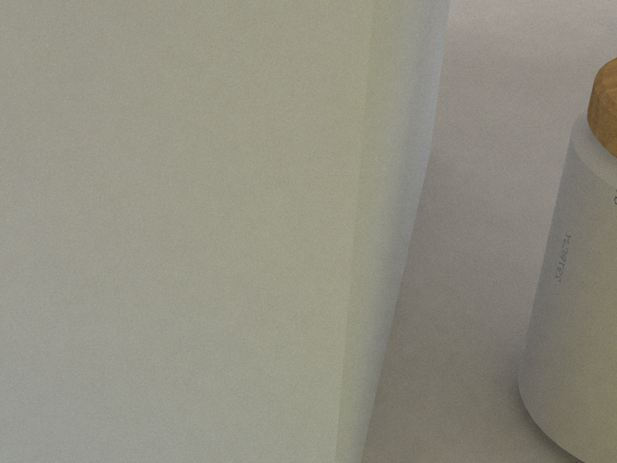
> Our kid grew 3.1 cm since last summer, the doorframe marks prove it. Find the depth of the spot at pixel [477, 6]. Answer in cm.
70.3
